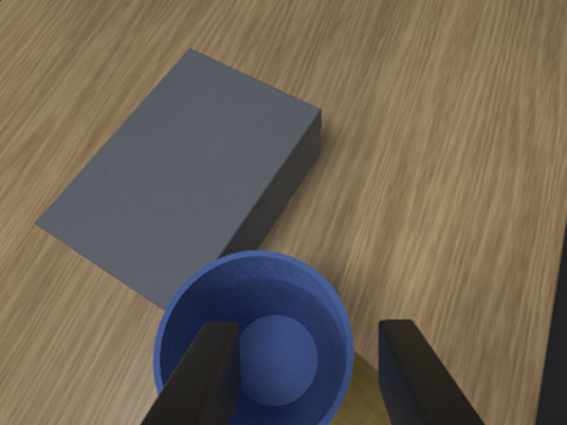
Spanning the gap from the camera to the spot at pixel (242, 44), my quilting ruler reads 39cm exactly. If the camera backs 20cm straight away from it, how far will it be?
59cm
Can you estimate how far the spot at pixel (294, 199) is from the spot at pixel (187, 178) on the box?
around 9cm
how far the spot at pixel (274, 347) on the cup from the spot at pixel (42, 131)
around 27.4cm
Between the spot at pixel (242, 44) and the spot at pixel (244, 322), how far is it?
around 25.7cm
